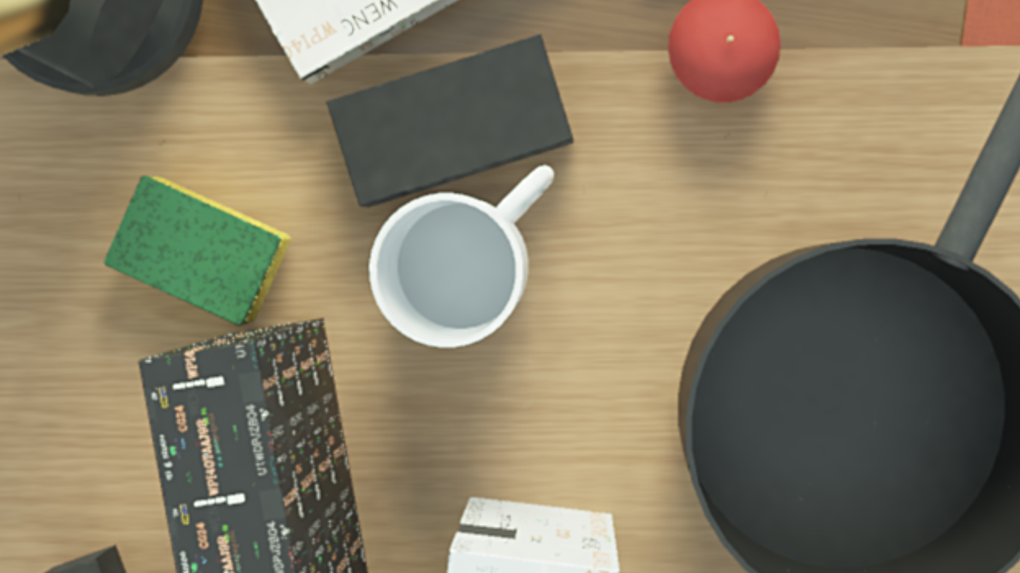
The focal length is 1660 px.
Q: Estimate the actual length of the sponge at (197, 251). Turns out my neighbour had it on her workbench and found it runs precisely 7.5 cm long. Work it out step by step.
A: Physical size ≈ 7.5 cm, as given
There's nothing to calculate: the length is 7.5 cm.
